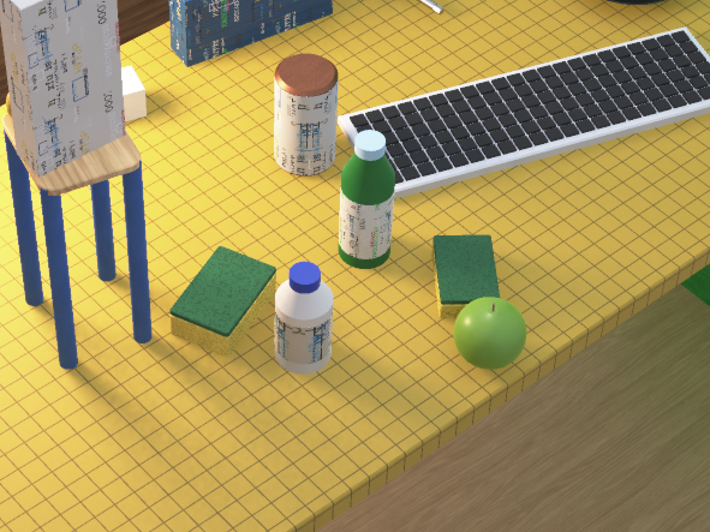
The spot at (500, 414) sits 3.1m from the camera.
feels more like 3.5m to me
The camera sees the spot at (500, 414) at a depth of 3.1m.
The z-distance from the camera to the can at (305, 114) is 2.1m.
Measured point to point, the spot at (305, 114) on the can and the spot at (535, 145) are 0.3m apart.
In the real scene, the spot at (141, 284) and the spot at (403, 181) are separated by 0.3m, point to point.
